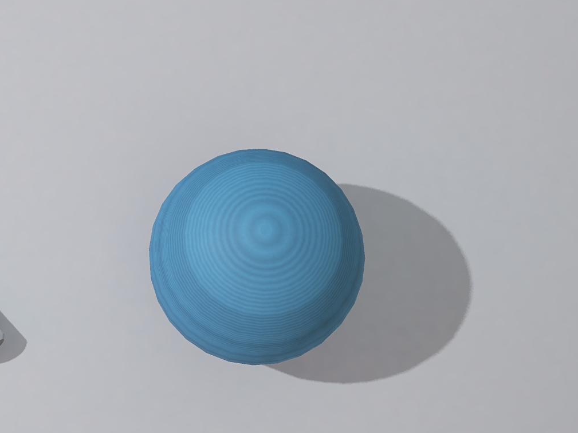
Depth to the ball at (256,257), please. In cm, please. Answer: 27.1 cm.
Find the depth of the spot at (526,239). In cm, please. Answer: 33.9 cm.
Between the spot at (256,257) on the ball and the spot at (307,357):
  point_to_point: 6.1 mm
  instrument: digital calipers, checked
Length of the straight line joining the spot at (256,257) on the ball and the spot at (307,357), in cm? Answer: It looks closer to 6.1 cm, so I'd double-check that 6.1 mm.
